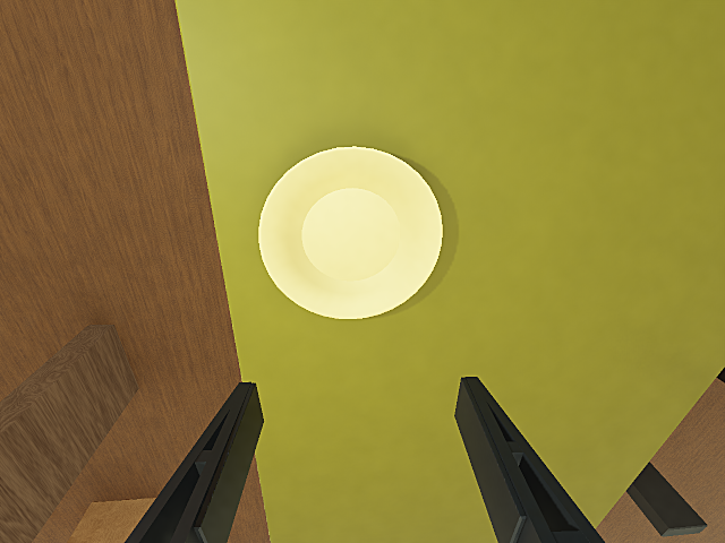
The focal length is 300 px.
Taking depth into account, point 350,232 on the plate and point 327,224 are 27 millimetres apart.
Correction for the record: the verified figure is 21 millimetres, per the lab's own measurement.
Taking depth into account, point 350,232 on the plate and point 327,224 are 21 millimetres apart.
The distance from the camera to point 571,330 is 352 millimetres.
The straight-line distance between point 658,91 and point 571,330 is 239 millimetres.
